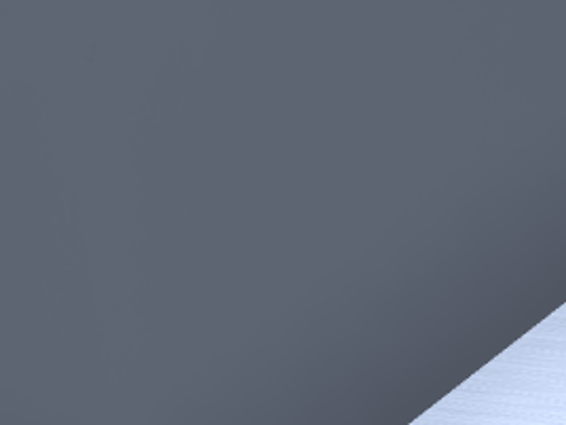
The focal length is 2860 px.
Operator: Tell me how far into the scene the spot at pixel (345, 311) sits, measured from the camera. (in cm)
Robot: Close to 45.4cm.
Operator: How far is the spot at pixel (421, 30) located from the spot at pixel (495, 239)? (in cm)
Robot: 4.8cm
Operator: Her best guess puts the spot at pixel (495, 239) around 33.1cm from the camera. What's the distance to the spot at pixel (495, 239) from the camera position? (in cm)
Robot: Estimated at 48.4cm.
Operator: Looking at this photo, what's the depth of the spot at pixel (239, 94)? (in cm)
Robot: Somewhere near 42cm.
